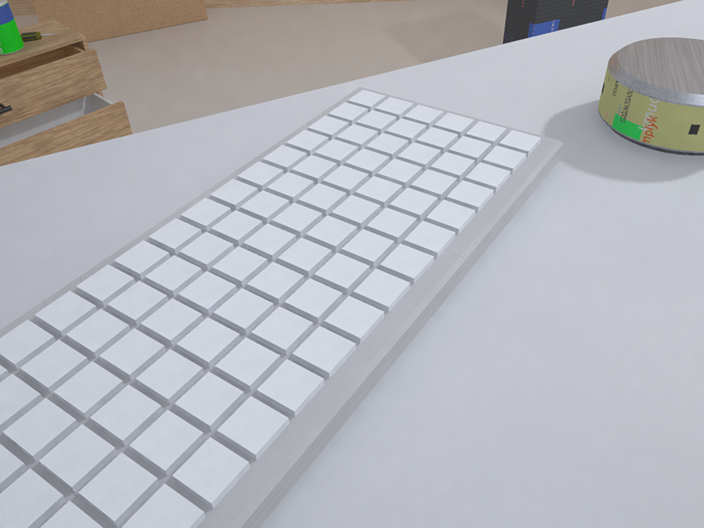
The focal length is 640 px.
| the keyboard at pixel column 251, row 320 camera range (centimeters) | 23.8 |
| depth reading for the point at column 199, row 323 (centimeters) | 24.2 |
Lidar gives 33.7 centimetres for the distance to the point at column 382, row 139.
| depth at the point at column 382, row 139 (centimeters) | 33.7 |
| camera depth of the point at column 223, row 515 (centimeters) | 18.3 |
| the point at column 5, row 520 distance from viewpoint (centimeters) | 18.1 |
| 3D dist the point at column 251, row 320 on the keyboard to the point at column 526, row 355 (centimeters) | 10.4 |
